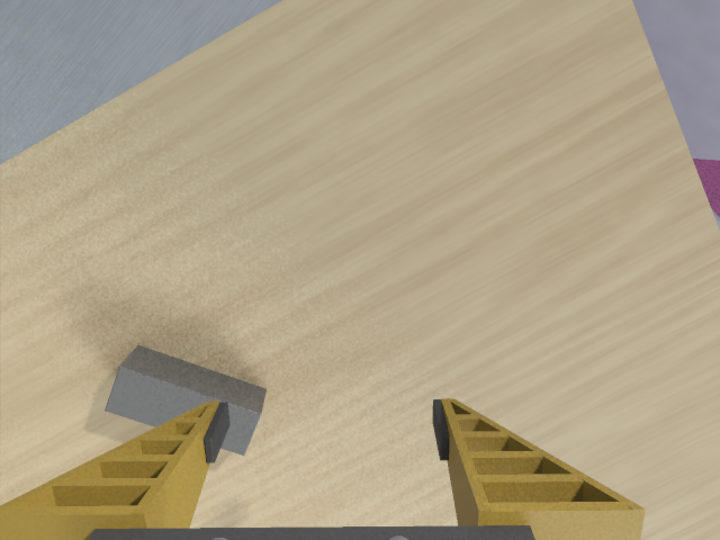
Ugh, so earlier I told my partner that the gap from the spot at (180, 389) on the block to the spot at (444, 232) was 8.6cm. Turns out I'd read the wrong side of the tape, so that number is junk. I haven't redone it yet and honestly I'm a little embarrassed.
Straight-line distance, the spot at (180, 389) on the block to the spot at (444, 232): 14.5cm.
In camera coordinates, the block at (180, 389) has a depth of 25.9cm.
